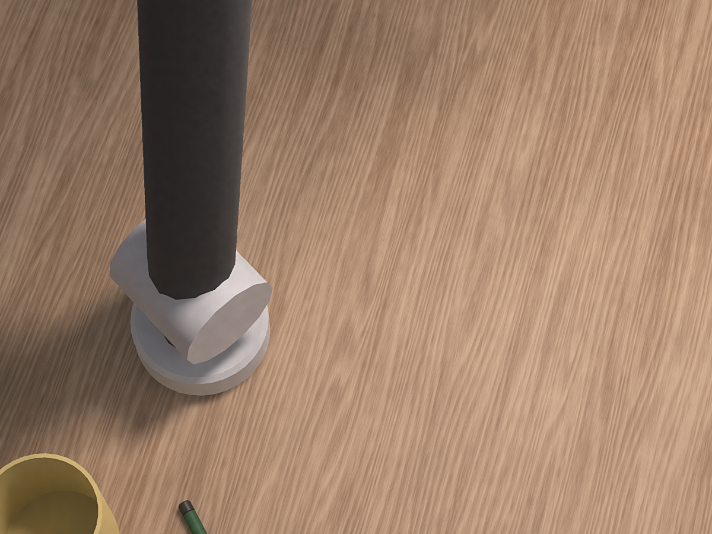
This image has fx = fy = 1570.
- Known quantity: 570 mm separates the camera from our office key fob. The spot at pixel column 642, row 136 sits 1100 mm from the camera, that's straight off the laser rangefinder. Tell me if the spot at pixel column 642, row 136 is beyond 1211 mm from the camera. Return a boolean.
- false
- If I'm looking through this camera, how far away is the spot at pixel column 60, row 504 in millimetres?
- 991 mm
